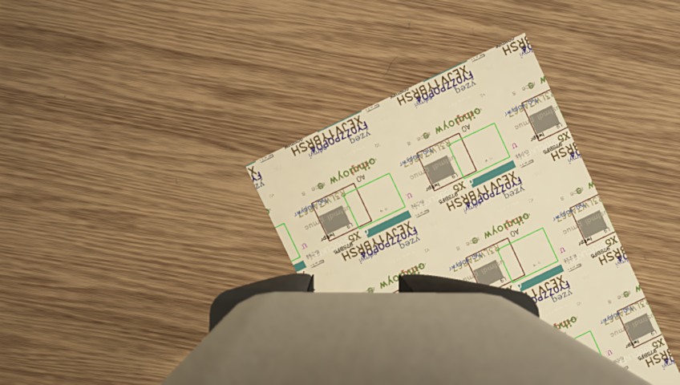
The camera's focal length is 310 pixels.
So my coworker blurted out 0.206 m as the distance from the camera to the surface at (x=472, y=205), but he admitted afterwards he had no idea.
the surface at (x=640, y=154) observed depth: 0.212 m
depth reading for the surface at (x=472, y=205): 0.211 m
